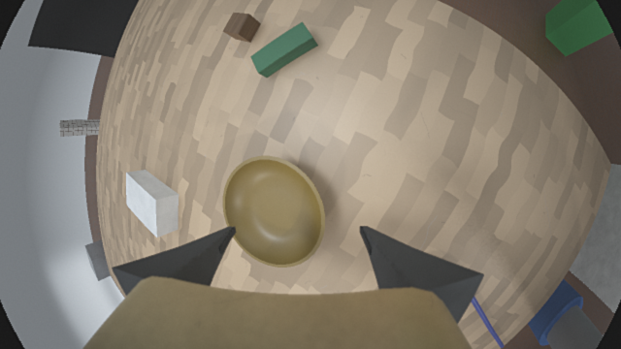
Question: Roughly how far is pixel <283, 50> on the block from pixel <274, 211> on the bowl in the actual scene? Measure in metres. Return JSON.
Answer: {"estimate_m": 0.143}

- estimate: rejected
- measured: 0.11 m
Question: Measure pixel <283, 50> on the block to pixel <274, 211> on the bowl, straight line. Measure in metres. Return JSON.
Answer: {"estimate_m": 0.11}

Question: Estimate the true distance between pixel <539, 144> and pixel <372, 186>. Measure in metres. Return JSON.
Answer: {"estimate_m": 0.132}

